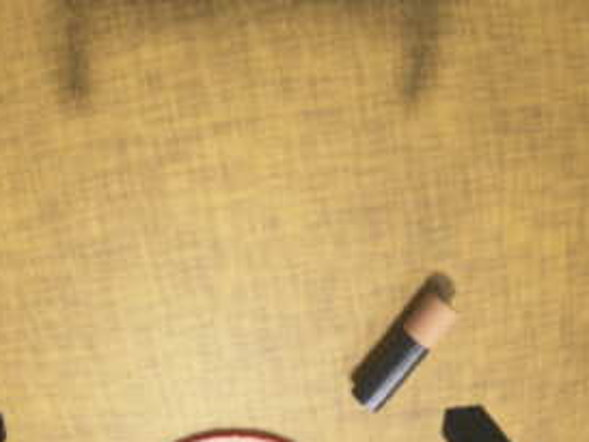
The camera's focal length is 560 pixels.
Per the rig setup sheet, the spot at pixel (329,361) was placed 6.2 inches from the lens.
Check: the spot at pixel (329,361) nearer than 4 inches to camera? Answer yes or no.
No.

